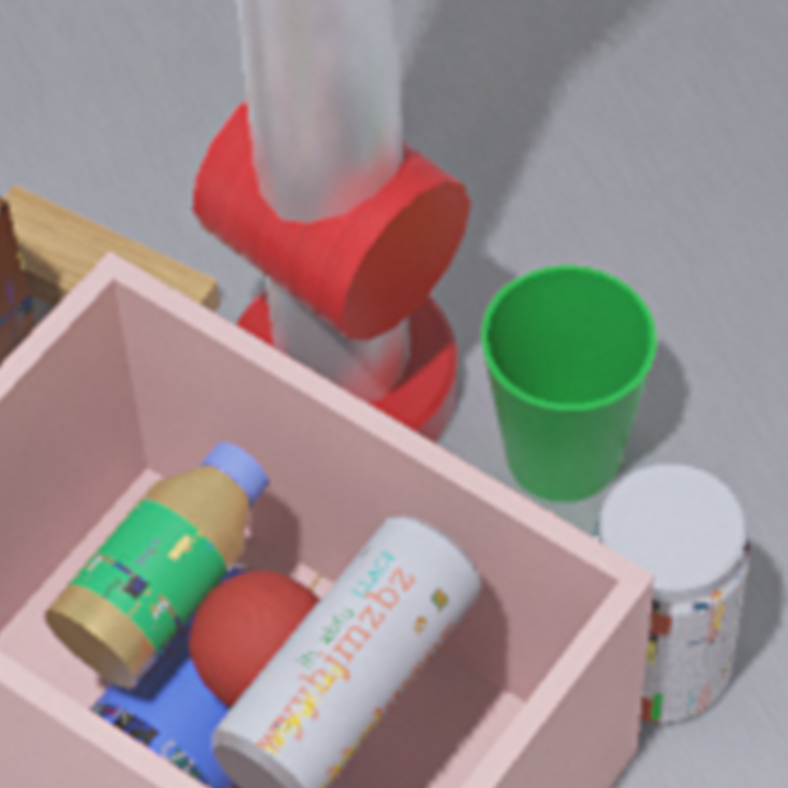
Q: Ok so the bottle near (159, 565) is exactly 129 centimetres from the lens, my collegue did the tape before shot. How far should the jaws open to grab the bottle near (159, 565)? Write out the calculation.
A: Depth = 129.0 cm (as stated)
Endpoints: (122, 523), (208, 595)
Size in pixels = √((208 − 122)² + (595 − 523)²) = 112 px
Focal length ≈ 2910 px
Physical size = depth × size in pixels ÷ focal length = 129.0 × 112 ÷ 2910 = 5.0 cm
